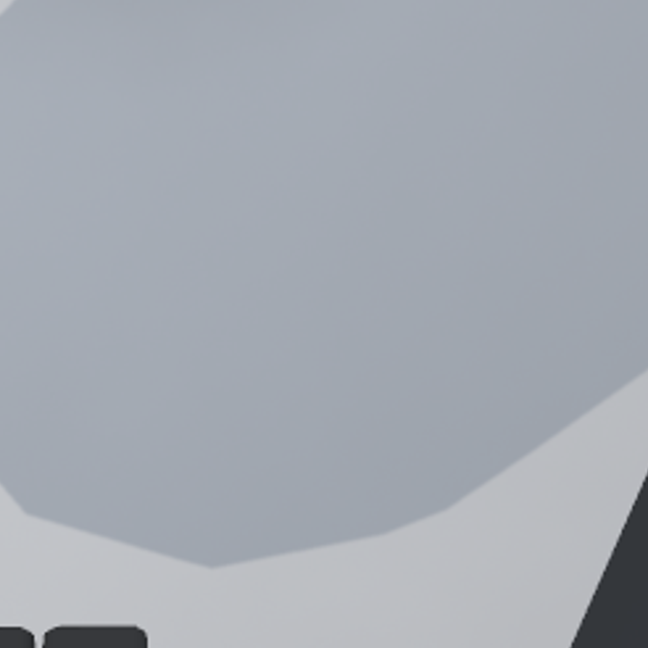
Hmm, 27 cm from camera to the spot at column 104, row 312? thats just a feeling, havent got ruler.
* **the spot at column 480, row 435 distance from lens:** 23 cm
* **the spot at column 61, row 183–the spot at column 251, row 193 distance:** 3 cm
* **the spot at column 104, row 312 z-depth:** 20 cm
